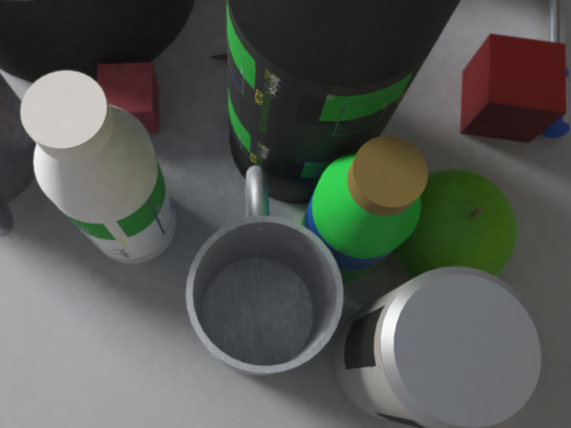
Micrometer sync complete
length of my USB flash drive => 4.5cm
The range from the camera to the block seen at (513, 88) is 35.7cm.
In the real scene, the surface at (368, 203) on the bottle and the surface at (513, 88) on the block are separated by 16.7cm, point to point.
